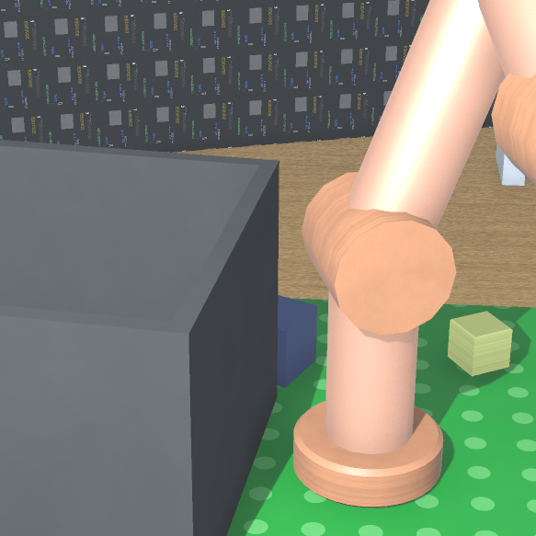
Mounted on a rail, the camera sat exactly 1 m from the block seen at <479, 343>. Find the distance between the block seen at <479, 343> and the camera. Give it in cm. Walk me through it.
Distance from the camera ≈ 100.0 cm (given)
So the depth is 100.0 cm.
